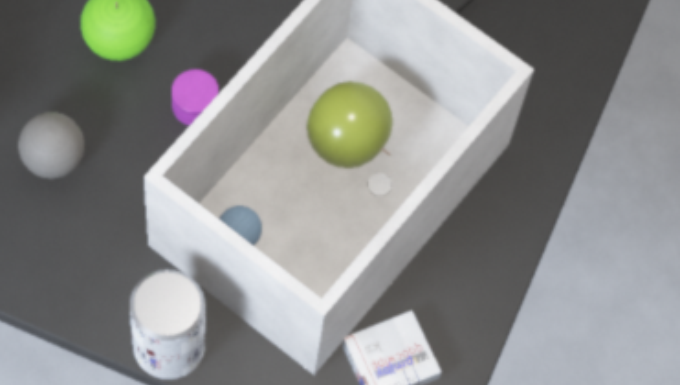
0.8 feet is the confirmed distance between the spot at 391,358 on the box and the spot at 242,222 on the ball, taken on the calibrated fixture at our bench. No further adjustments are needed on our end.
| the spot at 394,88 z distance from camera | 9.2 feet |
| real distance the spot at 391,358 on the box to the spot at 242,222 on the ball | 0.8 feet |
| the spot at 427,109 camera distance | 9.2 feet |
